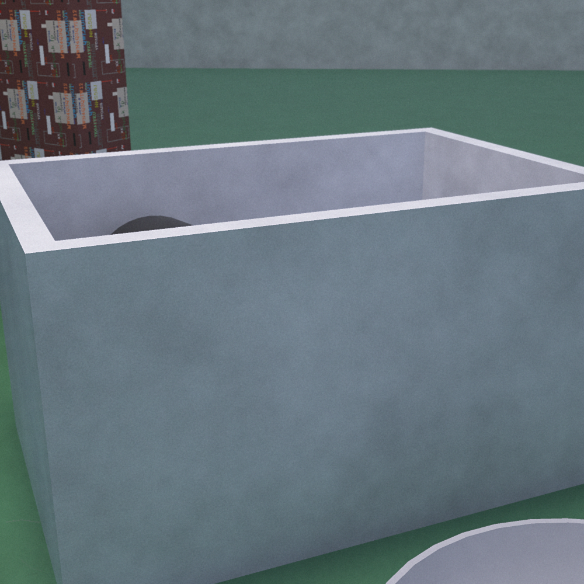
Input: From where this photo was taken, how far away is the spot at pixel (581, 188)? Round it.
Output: 42 cm
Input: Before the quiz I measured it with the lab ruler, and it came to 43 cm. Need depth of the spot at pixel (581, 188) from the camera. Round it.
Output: 43 cm
